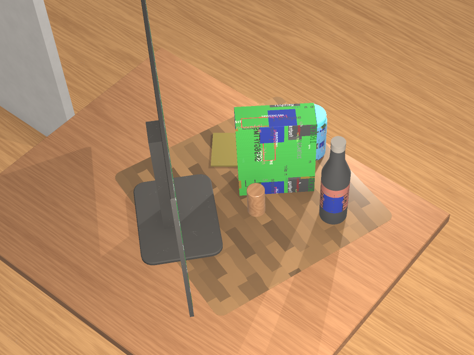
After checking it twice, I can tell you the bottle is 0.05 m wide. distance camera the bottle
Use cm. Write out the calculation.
Real size = 5.0 cm, as given
Opposite edges: (321, 179), (350, 181)
Apparent size = sqrt((350 - 321)^2 + (181 - 179)^2) = 29 px
Focal length: about 880 px
Depth = focal length * real size / apparent size = 880 * 5.0 / 29 = 151.7 cm
